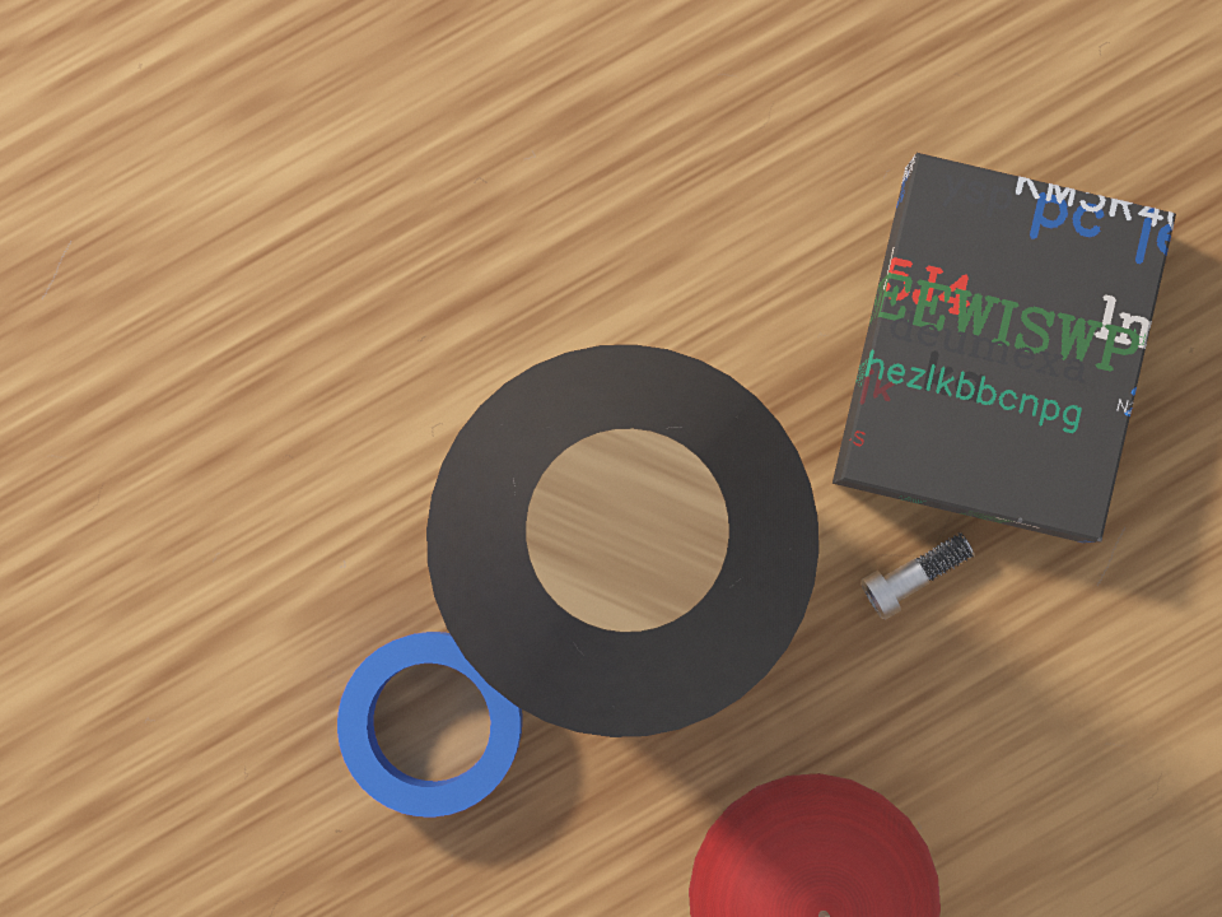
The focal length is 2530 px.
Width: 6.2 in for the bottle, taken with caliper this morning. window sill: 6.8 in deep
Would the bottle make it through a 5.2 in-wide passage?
No
